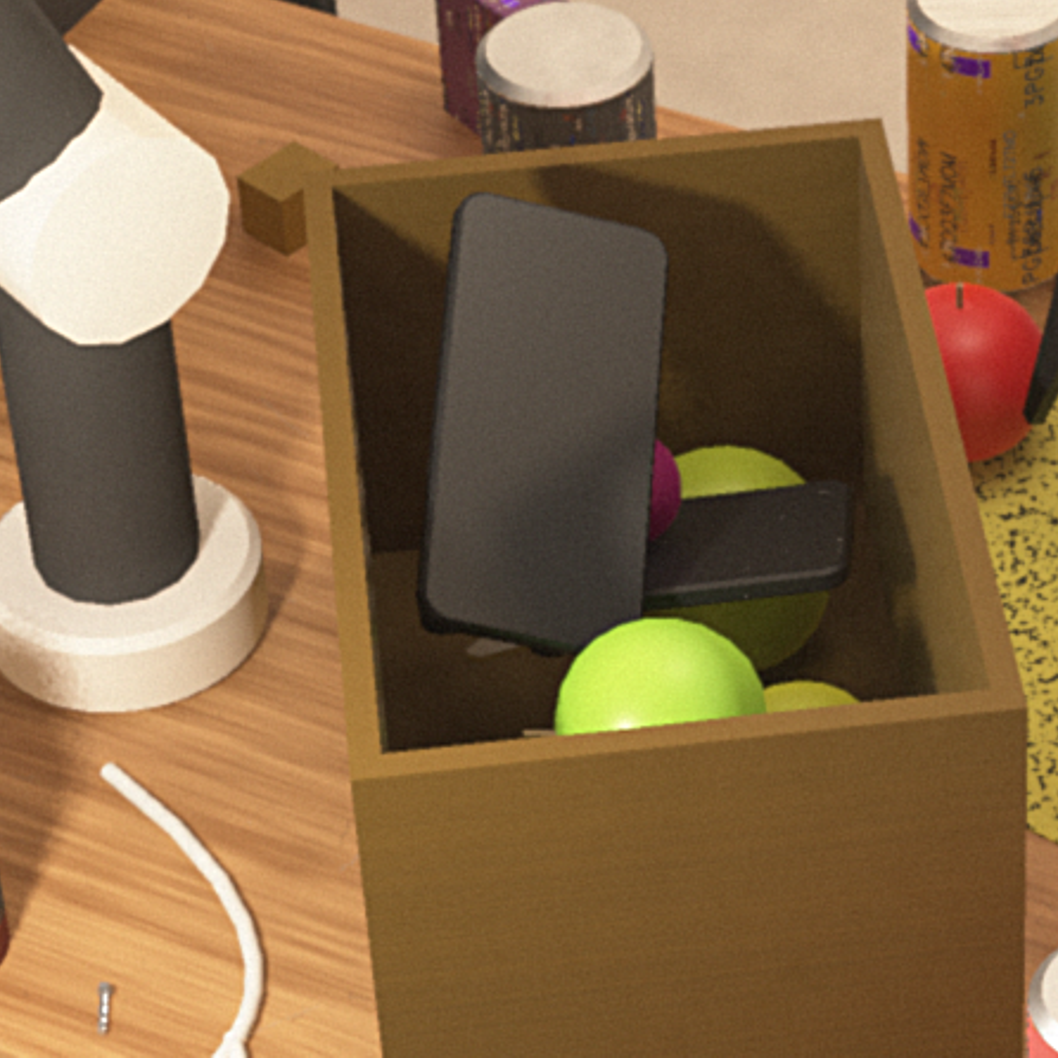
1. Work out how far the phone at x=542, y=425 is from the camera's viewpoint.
1.49 m
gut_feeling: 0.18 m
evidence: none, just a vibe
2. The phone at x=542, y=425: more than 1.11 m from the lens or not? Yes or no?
yes
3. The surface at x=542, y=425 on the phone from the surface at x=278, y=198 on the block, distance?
0.34 m
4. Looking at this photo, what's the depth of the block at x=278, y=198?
1.8 m
